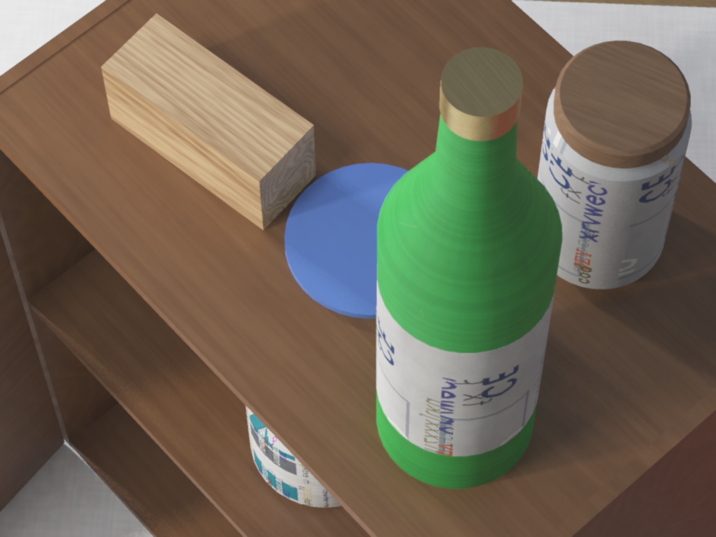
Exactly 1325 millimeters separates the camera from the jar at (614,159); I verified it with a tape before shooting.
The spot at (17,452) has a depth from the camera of 1963 millimeters.
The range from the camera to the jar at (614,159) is 1325 millimeters.
